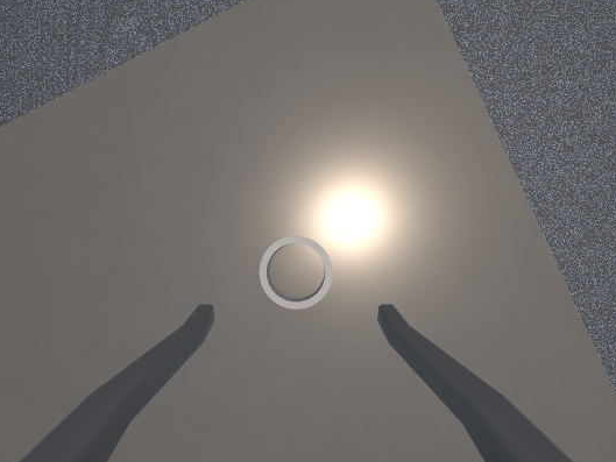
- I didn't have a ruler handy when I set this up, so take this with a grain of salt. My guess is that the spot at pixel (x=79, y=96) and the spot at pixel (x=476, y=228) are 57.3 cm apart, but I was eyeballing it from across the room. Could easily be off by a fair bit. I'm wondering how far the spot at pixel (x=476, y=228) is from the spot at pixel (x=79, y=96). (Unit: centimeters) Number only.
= 58.7
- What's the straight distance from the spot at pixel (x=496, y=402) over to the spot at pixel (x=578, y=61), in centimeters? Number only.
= 152.6
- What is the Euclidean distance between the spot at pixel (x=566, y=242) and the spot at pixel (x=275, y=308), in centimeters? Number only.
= 122.2
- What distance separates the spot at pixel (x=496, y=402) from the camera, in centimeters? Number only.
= 8.6
